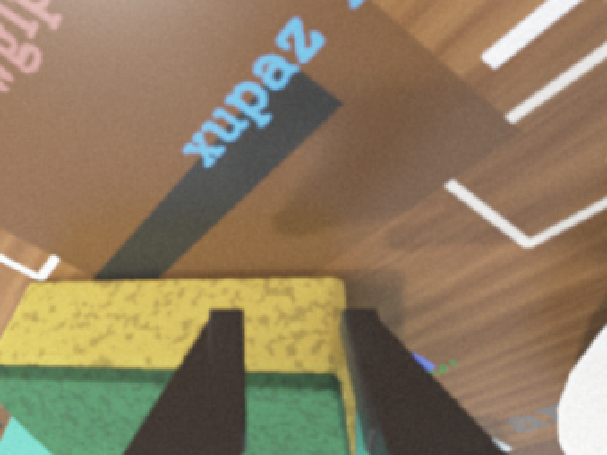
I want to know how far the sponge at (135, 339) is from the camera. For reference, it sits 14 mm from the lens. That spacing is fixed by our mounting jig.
14 mm can't be right. It looks like about 14 cm.
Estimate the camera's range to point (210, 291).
15 cm or so.
